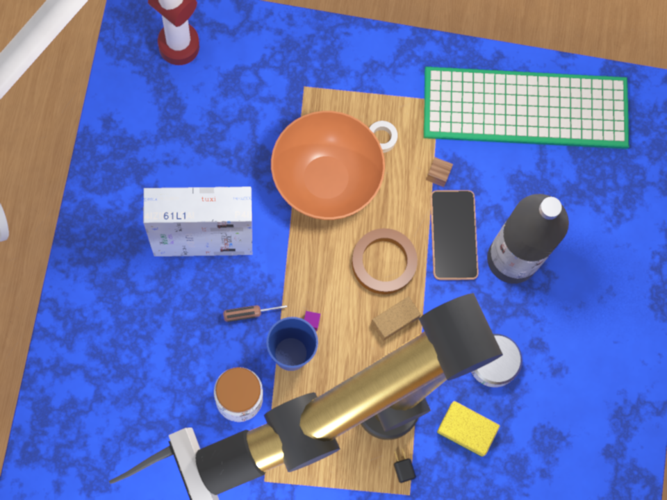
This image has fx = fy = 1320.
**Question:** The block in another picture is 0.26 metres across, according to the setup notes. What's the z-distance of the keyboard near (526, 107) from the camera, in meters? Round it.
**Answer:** 2.3 metres

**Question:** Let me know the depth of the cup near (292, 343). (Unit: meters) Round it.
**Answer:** 2.2 metres

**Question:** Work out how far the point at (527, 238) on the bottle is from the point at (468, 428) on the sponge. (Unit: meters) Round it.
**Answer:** 0.3 metres

